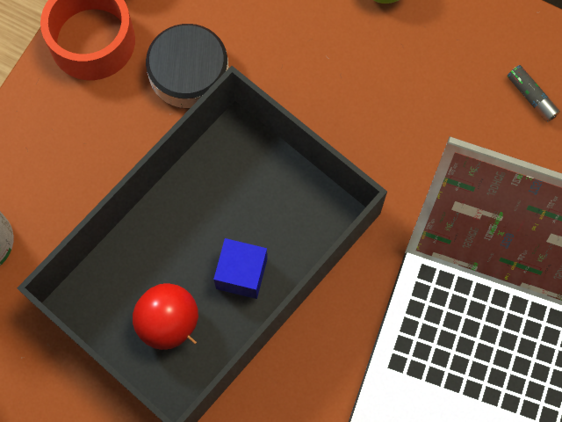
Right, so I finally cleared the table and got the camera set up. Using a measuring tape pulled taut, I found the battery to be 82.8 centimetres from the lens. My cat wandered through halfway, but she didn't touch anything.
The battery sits 82.8 centimetres from the camera.
